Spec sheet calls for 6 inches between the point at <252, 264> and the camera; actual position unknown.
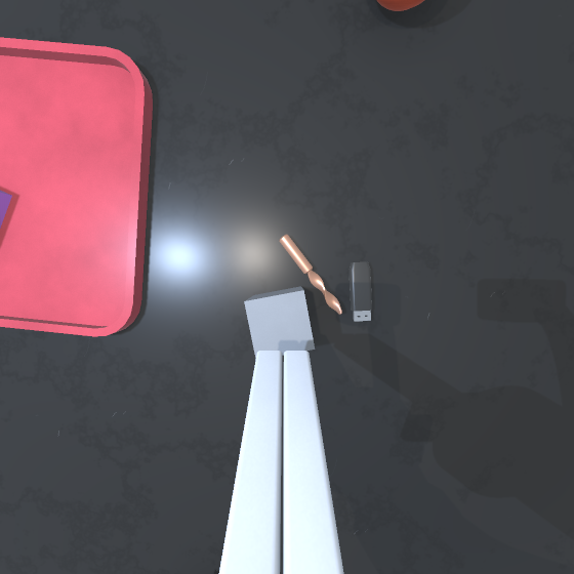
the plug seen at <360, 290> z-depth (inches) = 7
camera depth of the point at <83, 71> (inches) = 7
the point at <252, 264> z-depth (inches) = 8
